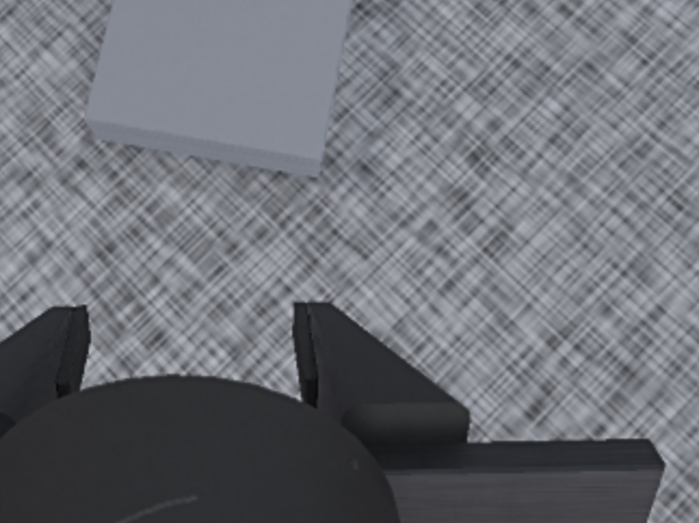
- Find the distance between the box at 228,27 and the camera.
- 36.8 centimetres
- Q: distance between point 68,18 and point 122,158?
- 8.1 centimetres
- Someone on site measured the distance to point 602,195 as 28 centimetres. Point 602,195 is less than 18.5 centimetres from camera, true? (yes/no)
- no
